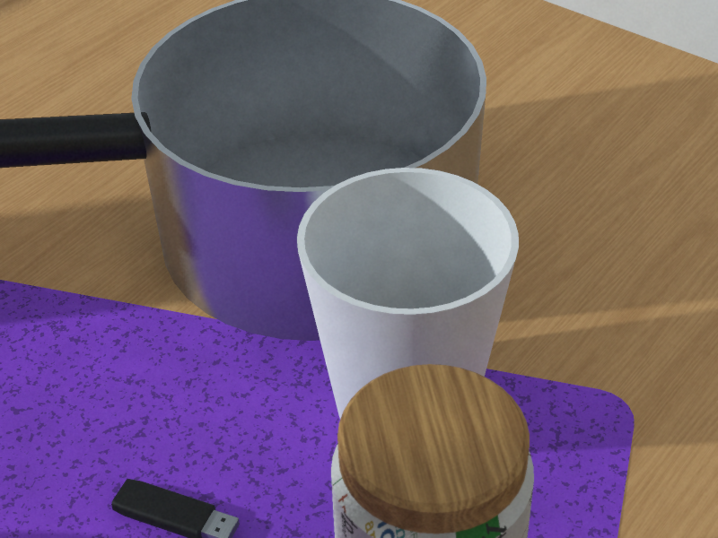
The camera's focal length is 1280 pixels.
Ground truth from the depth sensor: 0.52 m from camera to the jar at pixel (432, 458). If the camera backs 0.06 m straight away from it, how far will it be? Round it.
0.58 m
